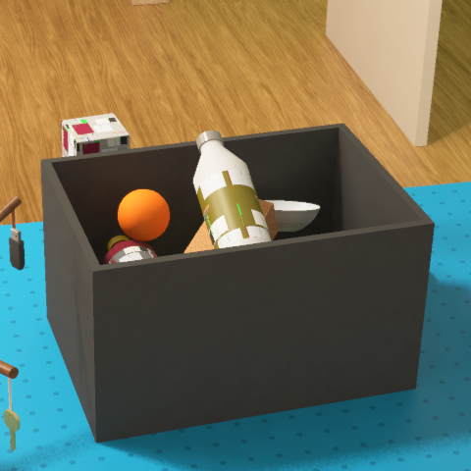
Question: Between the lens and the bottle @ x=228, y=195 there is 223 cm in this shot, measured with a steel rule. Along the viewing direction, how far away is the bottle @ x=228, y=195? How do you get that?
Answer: Distance from the camera = 223.0 cm (your figure)
So the depth is 223.0 cm.
